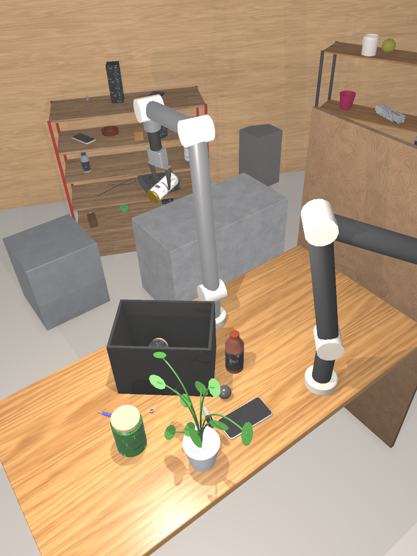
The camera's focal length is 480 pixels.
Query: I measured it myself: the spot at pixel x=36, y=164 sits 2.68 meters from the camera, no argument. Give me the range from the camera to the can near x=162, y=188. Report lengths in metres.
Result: about 1.31 meters
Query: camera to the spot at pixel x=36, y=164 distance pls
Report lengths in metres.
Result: 2.68 meters
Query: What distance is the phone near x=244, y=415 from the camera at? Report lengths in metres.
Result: about 1.08 meters
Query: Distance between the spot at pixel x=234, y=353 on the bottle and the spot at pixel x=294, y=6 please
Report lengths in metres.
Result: about 2.05 meters
